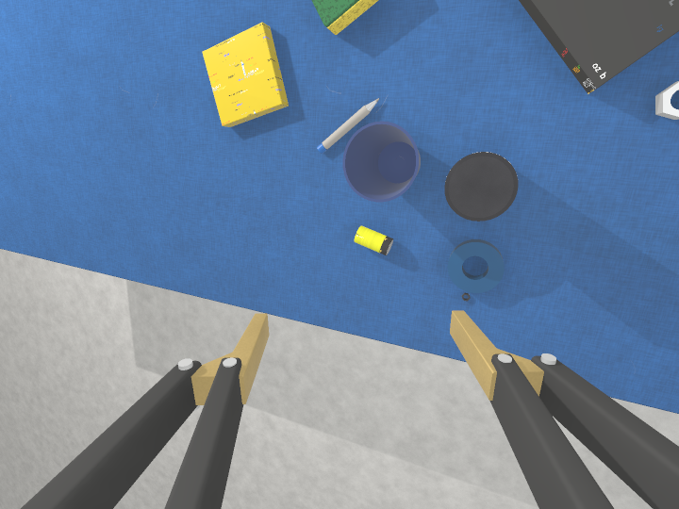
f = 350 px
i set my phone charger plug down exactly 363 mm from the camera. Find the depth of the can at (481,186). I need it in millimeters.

335 mm

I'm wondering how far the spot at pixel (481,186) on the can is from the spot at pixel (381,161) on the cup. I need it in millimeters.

176 mm

